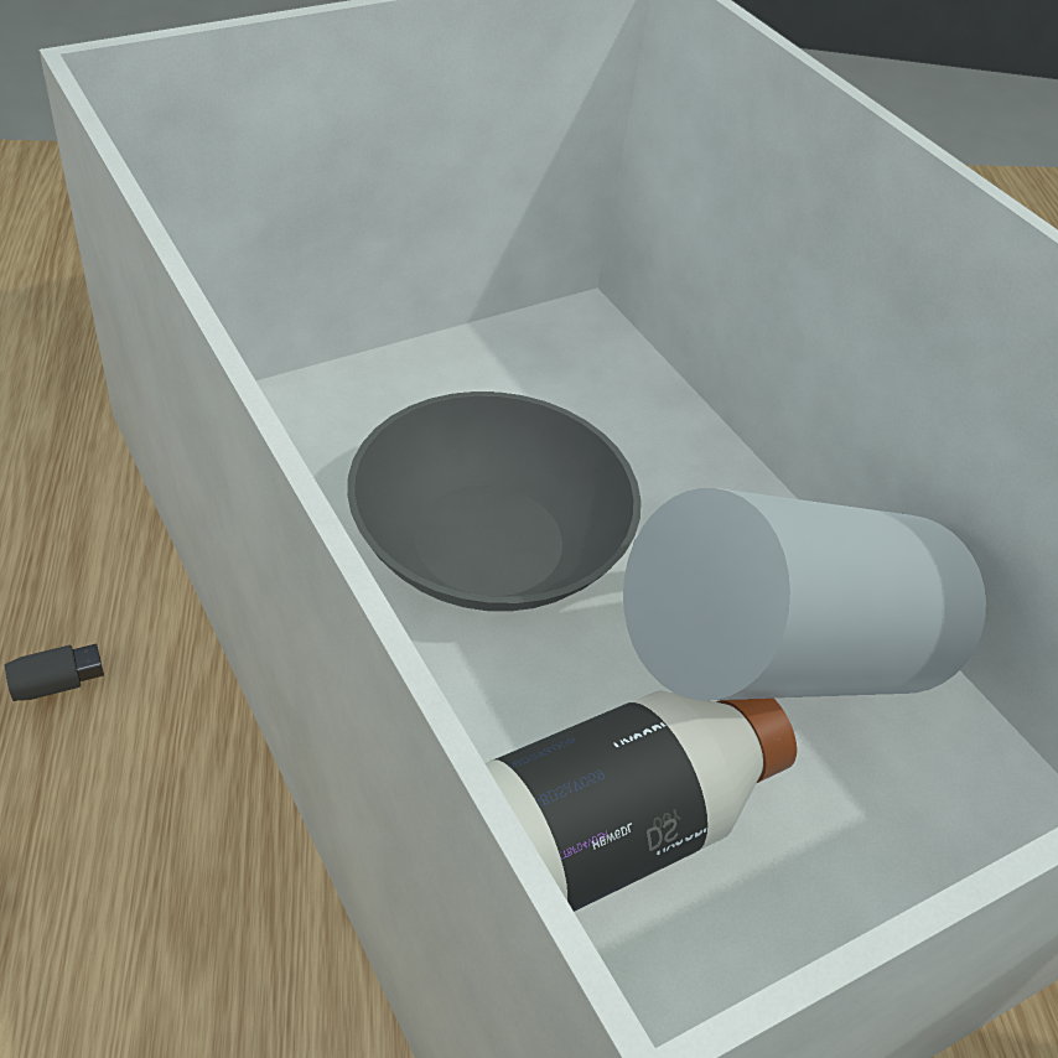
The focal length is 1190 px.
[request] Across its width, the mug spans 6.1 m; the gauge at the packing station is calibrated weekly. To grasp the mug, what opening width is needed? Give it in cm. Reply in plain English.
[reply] I think there's been a mix-up: it looks like 6.1 cm, not 6.1 m.
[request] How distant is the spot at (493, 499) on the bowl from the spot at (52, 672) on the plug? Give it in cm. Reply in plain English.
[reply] I get 19 cm.
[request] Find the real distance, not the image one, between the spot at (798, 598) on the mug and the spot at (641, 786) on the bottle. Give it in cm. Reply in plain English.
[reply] Around 7.4 cm.
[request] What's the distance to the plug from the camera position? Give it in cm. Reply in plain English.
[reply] Looks like 42.6 cm.
